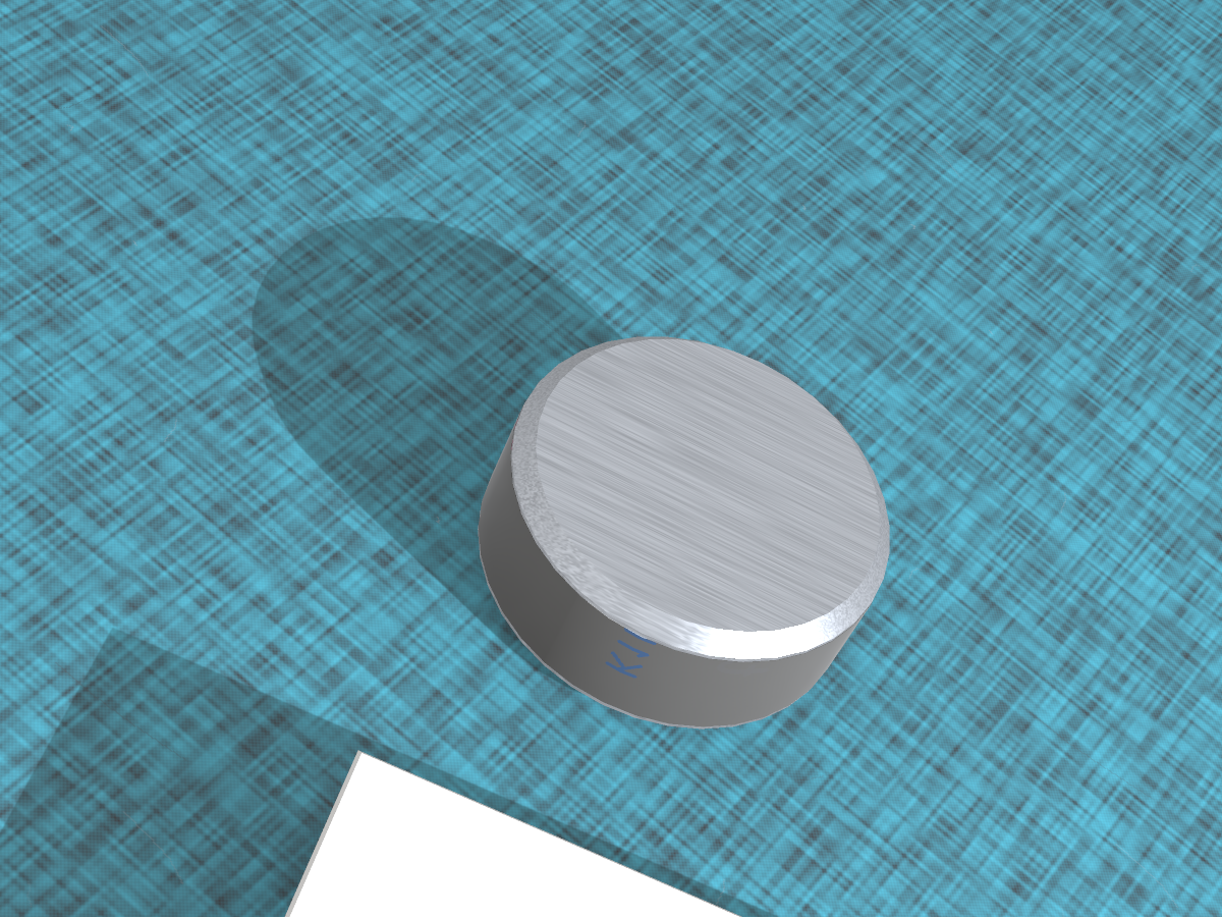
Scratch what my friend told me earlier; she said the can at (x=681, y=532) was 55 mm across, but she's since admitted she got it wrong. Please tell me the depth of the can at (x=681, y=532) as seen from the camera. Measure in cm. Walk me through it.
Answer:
Real size: about 8.2 cm
Endpoints: (510, 434), (852, 631)
Size in pixels = sqrt((852 - 510)^2 + (631 - 434)^2) = 395 px
Focal length: about 2560 px
Depth = focal length * real size / size in pixels = 2560 * 8.2 / 395 = 53.1 cm
